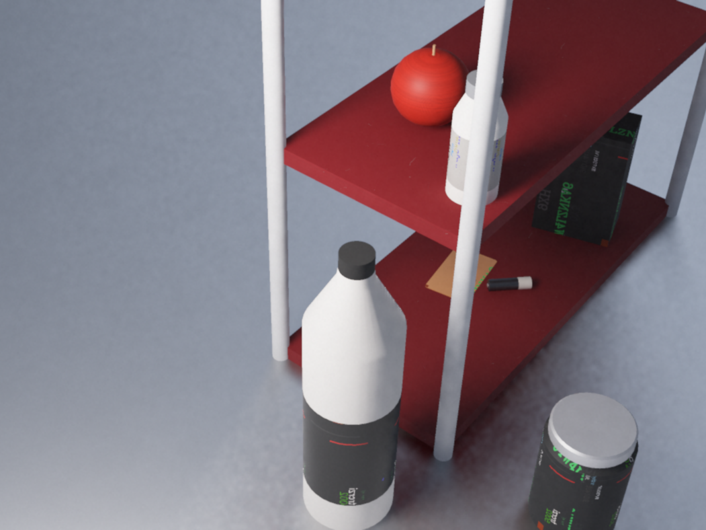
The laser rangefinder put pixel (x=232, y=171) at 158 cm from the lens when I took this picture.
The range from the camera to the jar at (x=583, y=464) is 104 cm.
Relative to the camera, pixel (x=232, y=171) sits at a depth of 158 cm.
